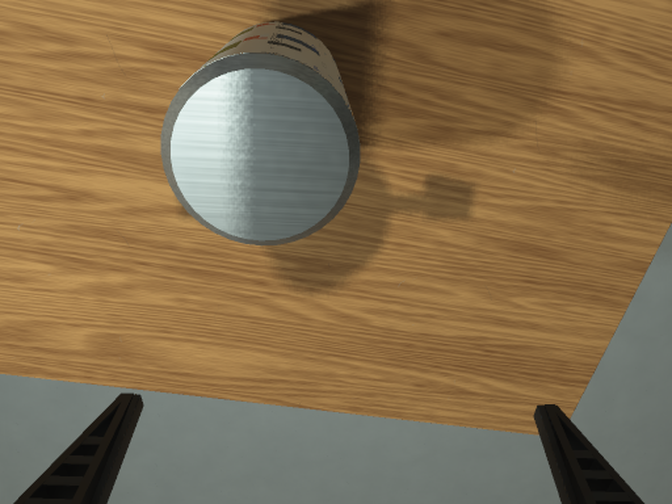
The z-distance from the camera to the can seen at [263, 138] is 17.4 centimetres.
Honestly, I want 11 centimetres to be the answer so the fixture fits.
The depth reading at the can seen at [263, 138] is 17.4 centimetres.
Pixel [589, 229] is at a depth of 33.3 centimetres.
